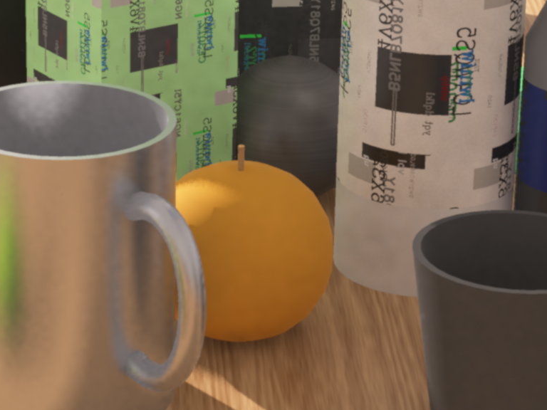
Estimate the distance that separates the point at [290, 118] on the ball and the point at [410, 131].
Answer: 0.094 m
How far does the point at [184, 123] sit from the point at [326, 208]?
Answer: 0.088 m
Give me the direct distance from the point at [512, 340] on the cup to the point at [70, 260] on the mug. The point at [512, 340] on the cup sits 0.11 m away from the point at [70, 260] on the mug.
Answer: 0.11 m
